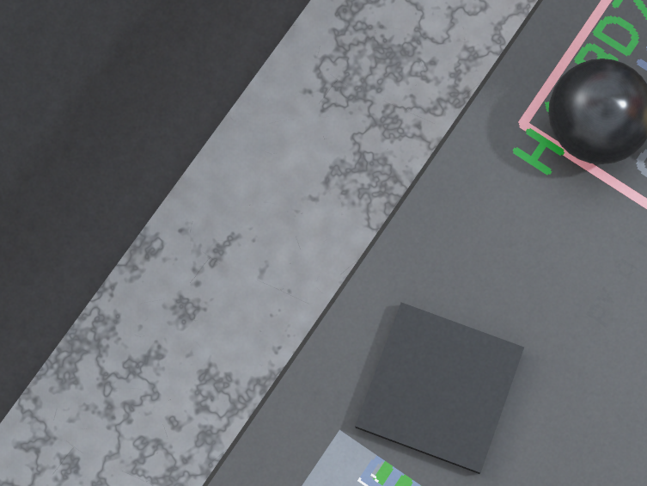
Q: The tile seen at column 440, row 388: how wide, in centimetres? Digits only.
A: 5.2
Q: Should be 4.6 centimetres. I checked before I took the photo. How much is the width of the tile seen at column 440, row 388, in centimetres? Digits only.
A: 4.6
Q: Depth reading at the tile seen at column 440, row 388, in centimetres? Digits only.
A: 57.3
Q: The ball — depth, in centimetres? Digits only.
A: 56.9
